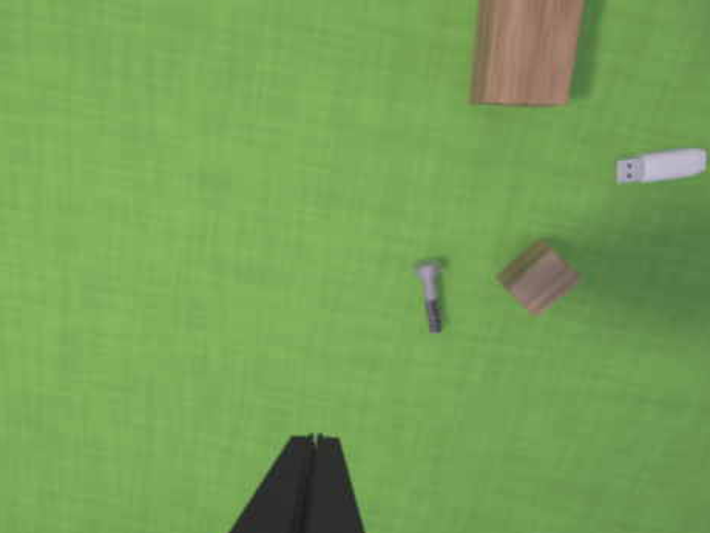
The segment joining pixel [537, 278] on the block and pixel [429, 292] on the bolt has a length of 5.7 centimeters.
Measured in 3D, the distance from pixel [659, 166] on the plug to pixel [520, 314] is 10.7 centimeters.
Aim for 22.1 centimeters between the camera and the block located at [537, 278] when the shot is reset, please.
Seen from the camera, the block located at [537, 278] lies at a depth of 22.9 centimeters.
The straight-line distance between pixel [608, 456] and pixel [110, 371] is 33 centimeters.
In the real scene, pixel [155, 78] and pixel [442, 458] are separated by 29.1 centimeters, point to point.
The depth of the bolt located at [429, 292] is 24.7 centimeters.
